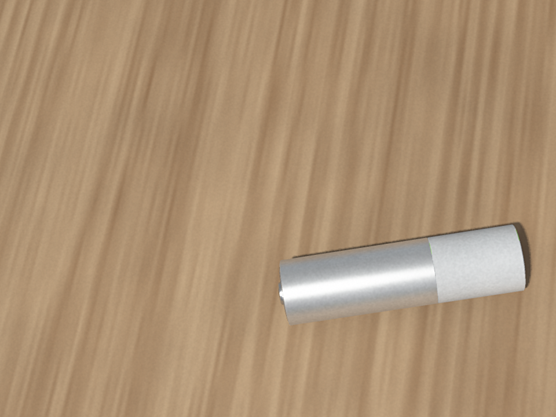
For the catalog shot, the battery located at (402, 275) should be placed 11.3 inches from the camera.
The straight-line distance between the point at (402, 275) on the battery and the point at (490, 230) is 1.1 inches.
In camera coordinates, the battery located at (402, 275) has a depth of 10.8 inches.
